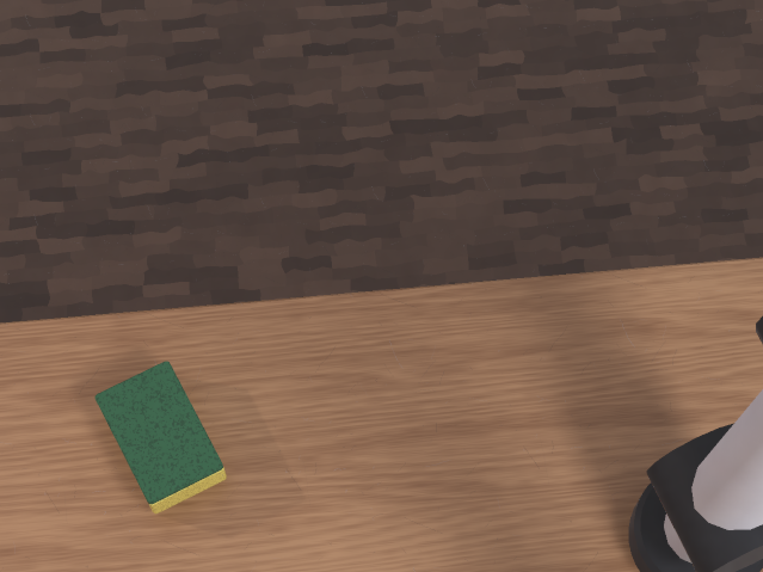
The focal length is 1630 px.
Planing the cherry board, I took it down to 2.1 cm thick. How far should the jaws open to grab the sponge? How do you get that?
Depth ~ 118.0 cm
Edge pixels: (125, 455), (197, 418)
Apparent size = sqrt((197 - 125)**2 + (455 - 418)**2) = 81 px
Real size = depth * apparent size / focal length = 118.0 * 81 / 1630 = 5.9 cm
